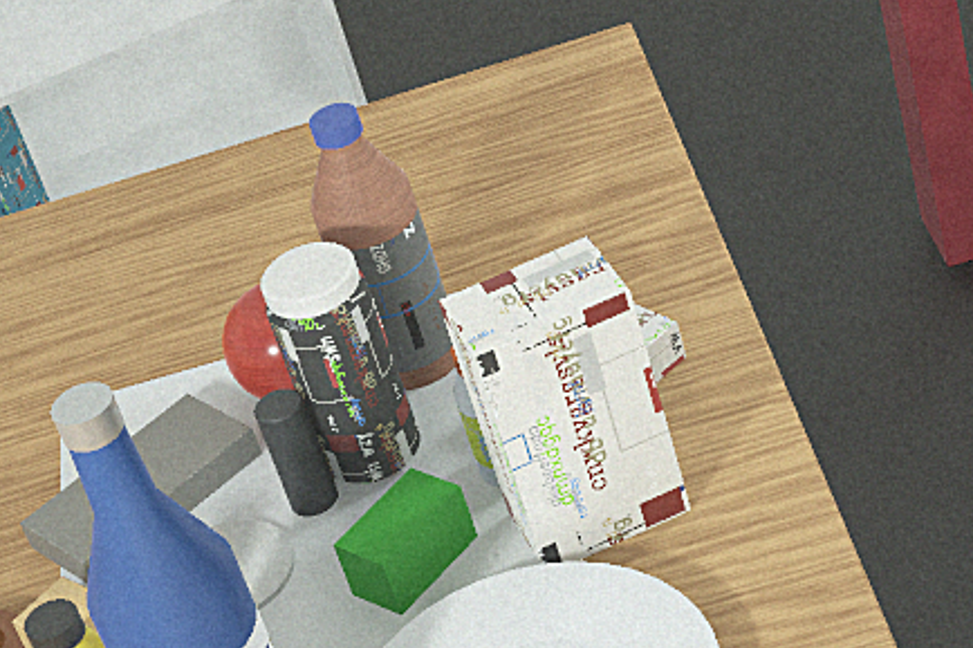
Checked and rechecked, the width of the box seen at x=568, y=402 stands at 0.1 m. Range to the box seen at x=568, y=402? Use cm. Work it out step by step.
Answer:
Real size ≈ 10.0 cm (from the question)
Opposite edges: (482, 431), (652, 375)
Apparent size = √((652 - 482)² + (431 - 375)²) = 179 px
Focal length ≈ 2640 px
Depth = focal length × real size / apparent size = 2640 × 10.0 / 179 = 147.5 cm
